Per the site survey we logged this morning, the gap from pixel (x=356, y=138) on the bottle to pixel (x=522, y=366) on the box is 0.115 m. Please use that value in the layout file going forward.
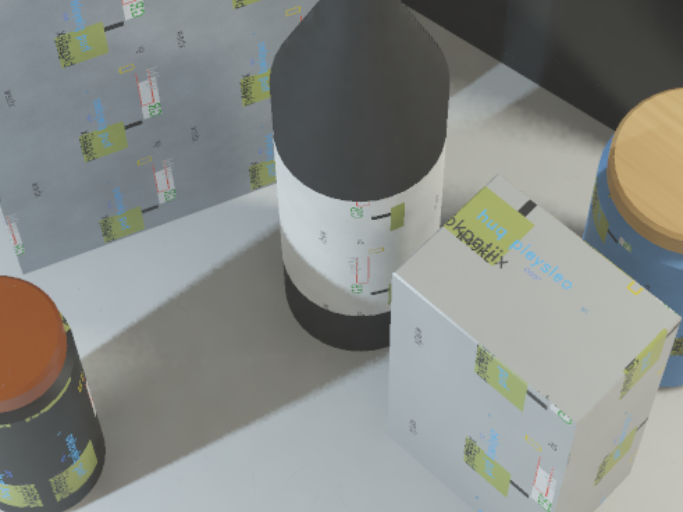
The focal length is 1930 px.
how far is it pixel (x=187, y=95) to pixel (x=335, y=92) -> 0.143 m
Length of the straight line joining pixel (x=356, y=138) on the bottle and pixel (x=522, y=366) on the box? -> 0.115 m
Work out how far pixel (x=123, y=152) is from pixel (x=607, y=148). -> 0.231 m
